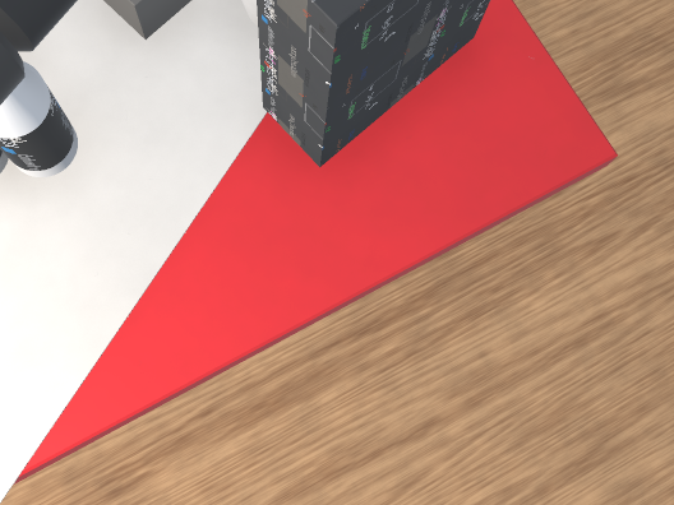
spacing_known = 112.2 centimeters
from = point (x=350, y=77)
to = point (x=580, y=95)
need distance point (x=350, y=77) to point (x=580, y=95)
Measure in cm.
112.2 centimetres.
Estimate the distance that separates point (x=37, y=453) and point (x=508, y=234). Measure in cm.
102.4 centimetres.
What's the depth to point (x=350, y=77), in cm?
51.6 centimetres.
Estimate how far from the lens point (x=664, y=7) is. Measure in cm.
159.3 centimetres.
